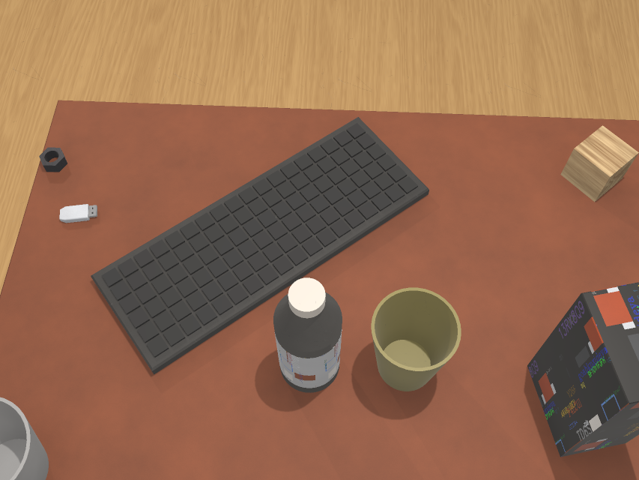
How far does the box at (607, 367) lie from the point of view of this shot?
53.7 cm
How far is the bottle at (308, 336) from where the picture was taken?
58.7 cm
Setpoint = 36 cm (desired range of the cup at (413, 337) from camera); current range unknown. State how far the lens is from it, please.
71 cm
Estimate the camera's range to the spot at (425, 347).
70.9 cm
